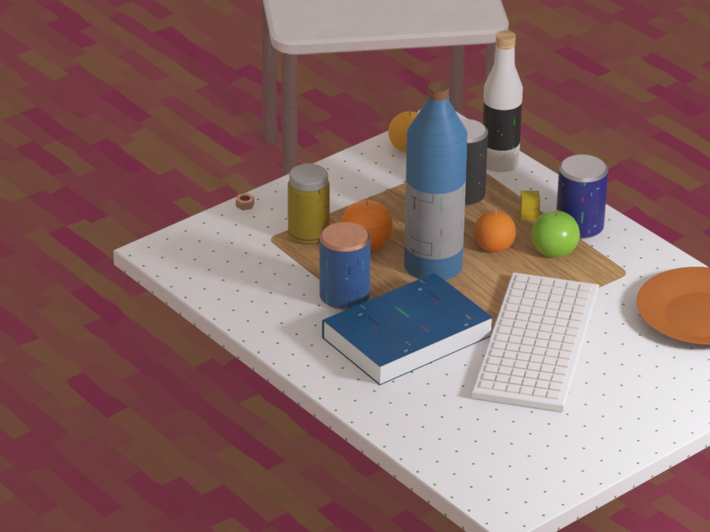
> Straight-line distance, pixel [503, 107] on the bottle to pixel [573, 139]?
1.36 m
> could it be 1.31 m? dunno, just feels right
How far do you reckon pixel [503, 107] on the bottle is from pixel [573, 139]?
1.36 m
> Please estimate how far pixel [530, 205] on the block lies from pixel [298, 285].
0.39 m
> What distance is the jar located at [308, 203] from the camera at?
4.12 m
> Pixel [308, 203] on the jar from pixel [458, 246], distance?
0.24 m
